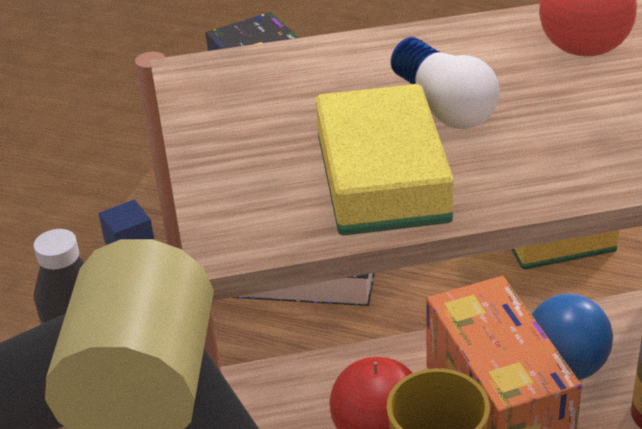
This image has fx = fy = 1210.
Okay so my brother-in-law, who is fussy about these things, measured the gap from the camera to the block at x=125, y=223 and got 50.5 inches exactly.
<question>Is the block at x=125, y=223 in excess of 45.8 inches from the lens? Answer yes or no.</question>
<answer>yes</answer>
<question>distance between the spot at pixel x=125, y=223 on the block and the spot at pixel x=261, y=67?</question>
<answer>I get 16.5 inches.</answer>
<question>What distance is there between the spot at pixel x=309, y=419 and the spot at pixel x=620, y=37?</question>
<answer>Straight line: 17.4 inches.</answer>
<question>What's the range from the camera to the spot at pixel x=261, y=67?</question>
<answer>Depth: 36 inches.</answer>
